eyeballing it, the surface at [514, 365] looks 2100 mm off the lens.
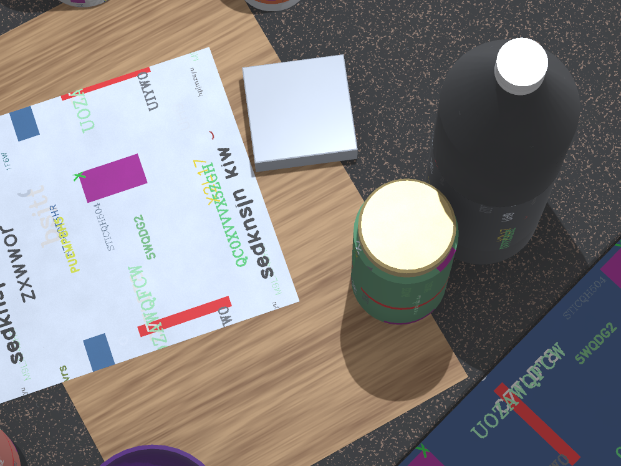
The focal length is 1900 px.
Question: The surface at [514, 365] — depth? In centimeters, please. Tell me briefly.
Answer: Roughly 219.9 cm.

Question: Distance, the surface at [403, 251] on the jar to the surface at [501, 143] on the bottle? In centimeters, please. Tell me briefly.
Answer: Just about 12.2 cm.

